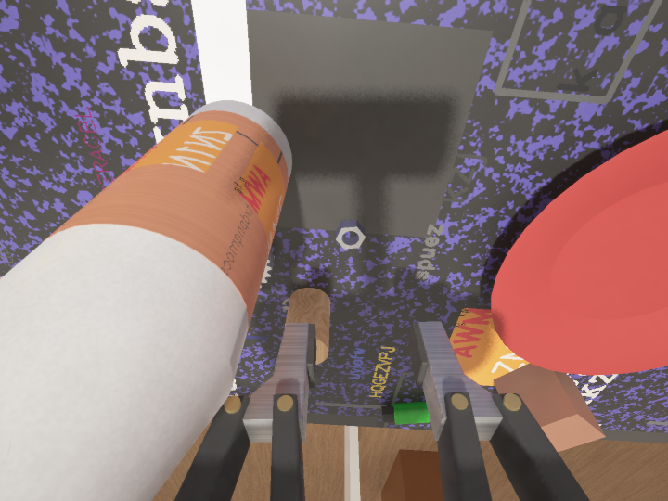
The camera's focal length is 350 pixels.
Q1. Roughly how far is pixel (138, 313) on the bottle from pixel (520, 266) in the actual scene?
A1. 16.8 cm

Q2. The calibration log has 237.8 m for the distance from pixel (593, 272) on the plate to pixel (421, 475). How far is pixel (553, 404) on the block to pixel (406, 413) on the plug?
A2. 10 cm

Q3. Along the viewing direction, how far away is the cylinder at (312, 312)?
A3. 18.8 cm

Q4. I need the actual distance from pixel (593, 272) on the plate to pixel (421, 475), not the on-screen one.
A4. About 237.8 cm, going by the photo. Is 237.8 m a typo?

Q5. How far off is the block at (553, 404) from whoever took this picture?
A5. 21.6 cm

